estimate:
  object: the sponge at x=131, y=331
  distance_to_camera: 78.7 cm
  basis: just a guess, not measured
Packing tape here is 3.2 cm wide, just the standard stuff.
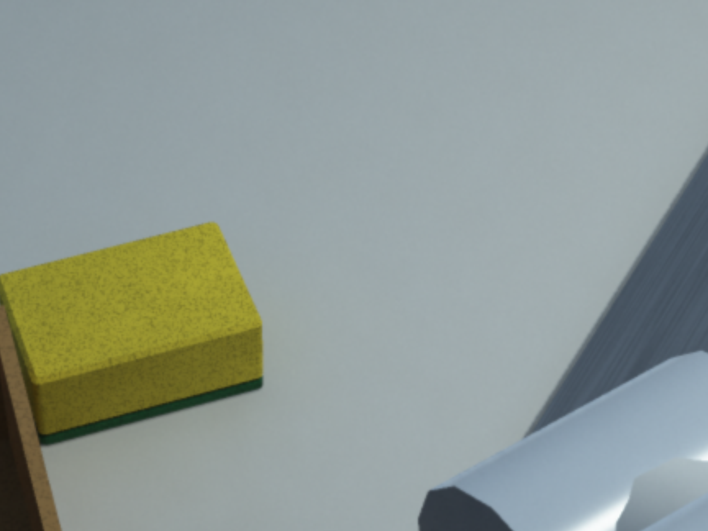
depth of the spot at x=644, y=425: 64.9 cm.
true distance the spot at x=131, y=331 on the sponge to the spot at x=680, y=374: 31.4 cm.
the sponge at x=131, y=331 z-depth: 92.5 cm.
